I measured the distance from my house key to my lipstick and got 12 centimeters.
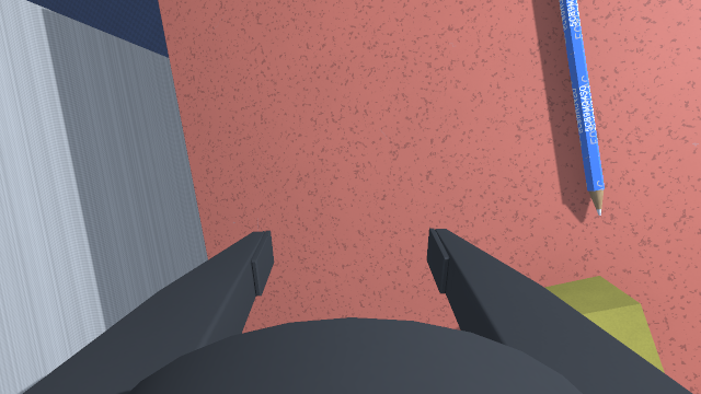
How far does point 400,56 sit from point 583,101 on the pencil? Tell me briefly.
It's about 9.7 centimeters.
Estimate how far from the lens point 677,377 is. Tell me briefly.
It's roughly 16.7 centimeters from the lens.
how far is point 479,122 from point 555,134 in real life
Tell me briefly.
I get 3.9 centimeters.
